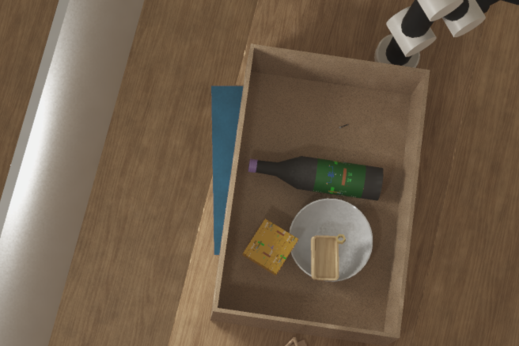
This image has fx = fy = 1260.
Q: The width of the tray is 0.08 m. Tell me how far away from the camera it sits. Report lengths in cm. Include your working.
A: Real size ≈ 8.0 cm (given)
Opposite edges: (311, 258), (338, 258)
Size in the image = 338 − 311 = 27 px
Distance = focal length × real size ÷ size in the image = 1260 × 8.0 ÷ 27 = 373.3 cm
